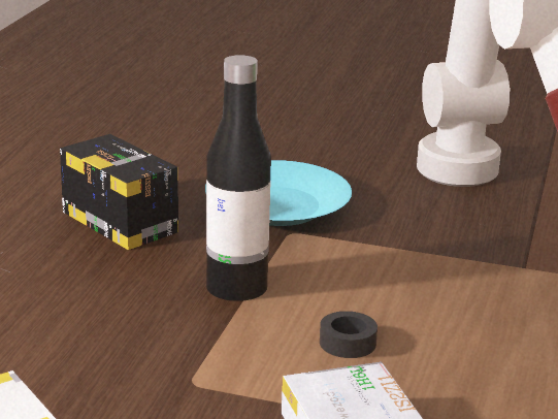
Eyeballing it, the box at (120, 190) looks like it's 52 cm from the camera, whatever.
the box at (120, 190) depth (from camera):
129 cm
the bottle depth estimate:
116 cm
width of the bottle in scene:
6 cm
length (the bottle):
24 cm
